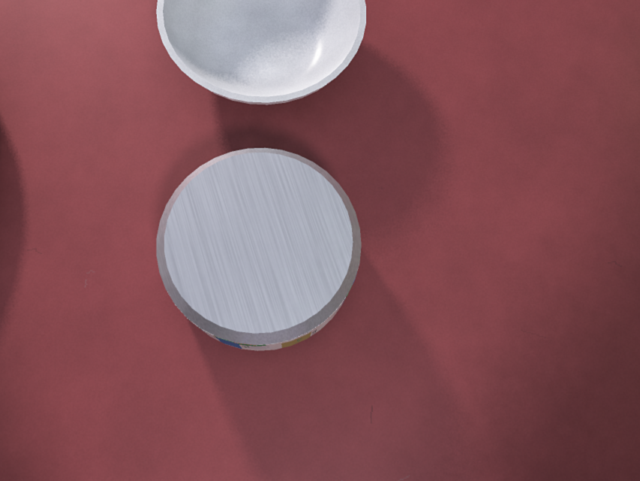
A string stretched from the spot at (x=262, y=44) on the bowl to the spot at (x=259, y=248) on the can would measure 4.8 inches.
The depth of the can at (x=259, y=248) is 9.1 inches.
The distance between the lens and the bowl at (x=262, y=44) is 11.5 inches.
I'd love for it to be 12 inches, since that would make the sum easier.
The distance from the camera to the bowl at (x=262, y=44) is 11.5 inches.
